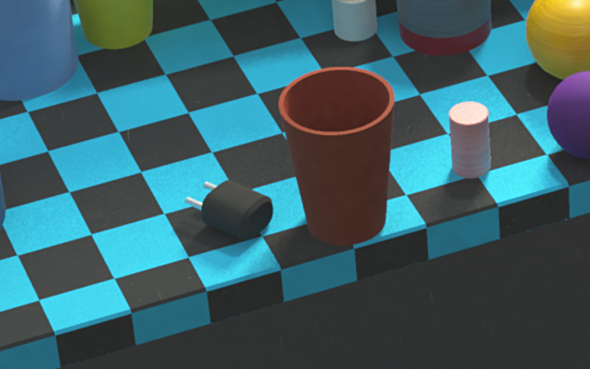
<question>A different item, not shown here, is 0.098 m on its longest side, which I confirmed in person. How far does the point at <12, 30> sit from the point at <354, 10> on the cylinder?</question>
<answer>0.24 m</answer>
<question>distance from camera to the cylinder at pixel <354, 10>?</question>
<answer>2.1 m</answer>
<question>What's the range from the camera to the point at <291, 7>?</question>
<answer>2.15 m</answer>
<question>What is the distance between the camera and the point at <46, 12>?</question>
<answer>2.06 m</answer>
